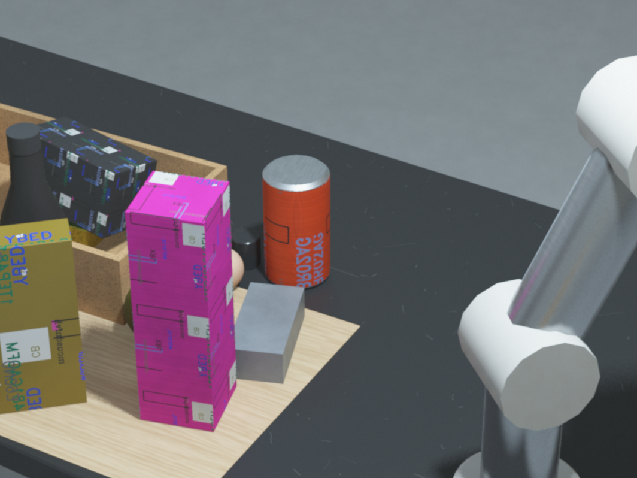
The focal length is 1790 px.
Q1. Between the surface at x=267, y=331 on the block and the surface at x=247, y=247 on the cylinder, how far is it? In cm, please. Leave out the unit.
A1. 16

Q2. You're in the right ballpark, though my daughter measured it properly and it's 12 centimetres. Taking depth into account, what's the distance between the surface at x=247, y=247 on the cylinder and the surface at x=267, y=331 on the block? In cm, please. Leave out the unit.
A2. 12

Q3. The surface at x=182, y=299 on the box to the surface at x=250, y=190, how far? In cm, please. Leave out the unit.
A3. 34

